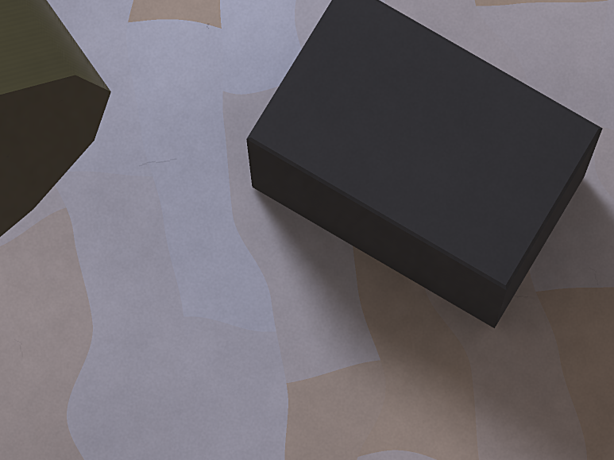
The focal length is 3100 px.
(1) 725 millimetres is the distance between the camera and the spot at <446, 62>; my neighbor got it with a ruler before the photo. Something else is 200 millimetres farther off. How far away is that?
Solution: That comes to 925 millimetres.
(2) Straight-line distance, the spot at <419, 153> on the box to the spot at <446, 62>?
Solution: It comes to 23 millimetres.
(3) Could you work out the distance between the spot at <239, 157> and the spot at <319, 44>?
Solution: 61 millimetres
